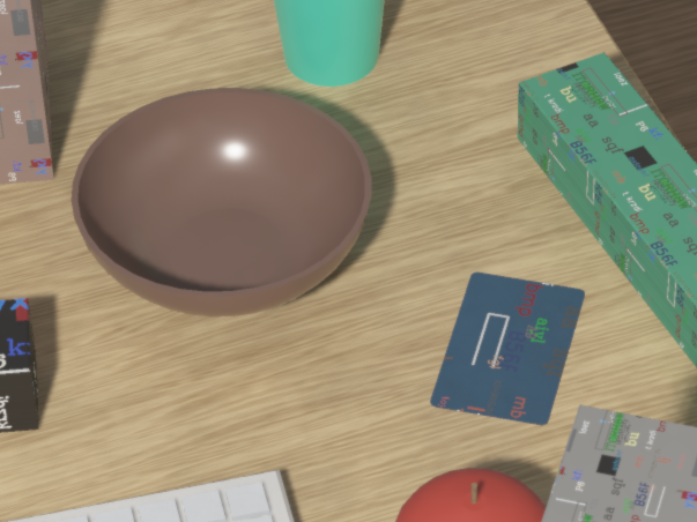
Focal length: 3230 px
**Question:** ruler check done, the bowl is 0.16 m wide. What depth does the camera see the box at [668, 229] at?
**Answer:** Roughly 1.72 m

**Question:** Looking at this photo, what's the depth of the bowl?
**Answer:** Roughly 1.79 m

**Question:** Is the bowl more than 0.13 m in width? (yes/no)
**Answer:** Yes

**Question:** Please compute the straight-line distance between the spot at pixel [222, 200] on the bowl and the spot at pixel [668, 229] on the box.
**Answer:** Roughly 0.25 m

